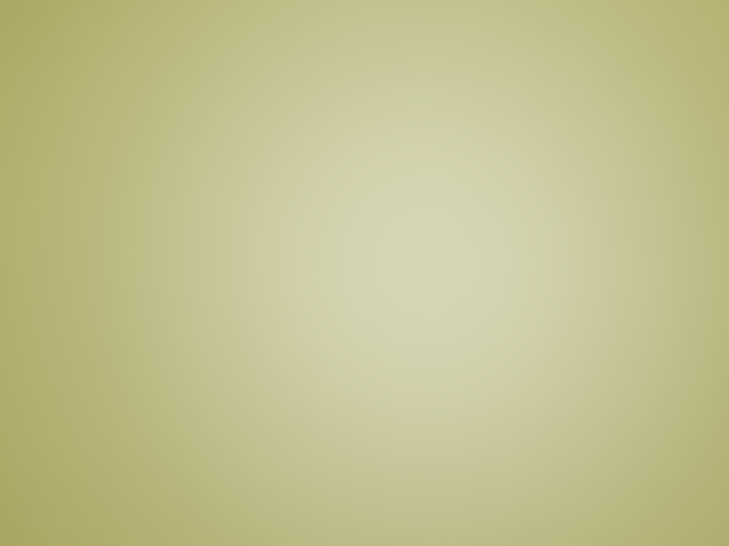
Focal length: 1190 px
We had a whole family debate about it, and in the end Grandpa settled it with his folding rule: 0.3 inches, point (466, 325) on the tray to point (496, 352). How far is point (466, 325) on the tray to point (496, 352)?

0.3 inches

